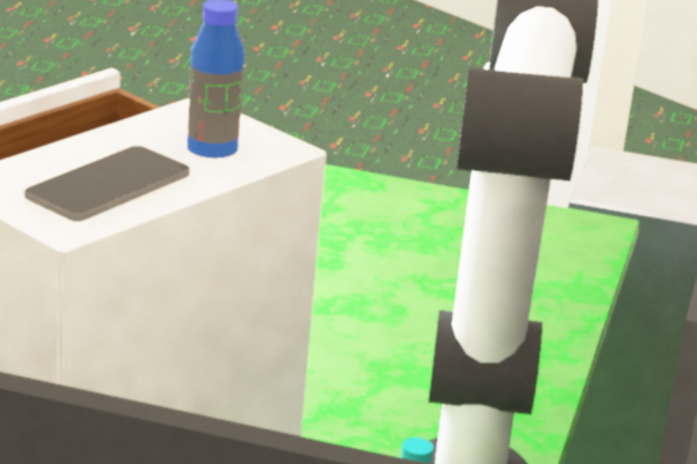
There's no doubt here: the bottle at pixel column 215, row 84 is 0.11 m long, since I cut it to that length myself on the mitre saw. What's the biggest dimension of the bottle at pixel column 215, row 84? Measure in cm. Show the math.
True span ~ 11.0 cm, as given
No estimate is needed, so the answer is 11.0 cm.
